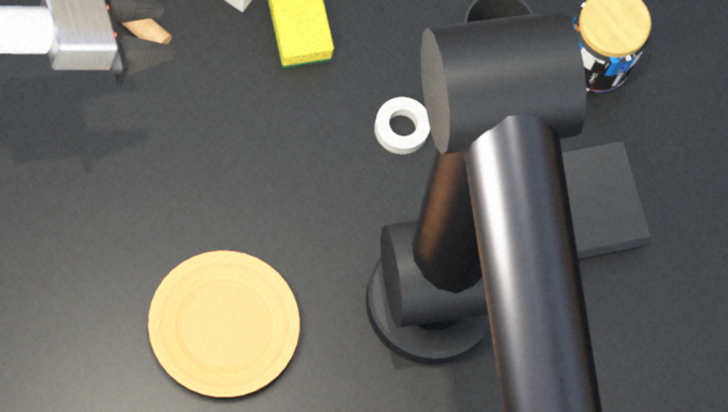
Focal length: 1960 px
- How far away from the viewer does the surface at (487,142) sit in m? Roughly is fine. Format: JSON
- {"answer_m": 1.6}
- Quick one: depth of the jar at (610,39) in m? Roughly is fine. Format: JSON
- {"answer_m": 2.1}
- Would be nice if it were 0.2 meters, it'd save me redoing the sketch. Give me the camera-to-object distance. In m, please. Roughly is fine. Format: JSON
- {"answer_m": 2.1}
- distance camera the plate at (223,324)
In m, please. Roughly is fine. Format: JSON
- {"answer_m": 2.1}
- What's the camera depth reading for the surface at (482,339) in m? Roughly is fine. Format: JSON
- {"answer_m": 2.1}
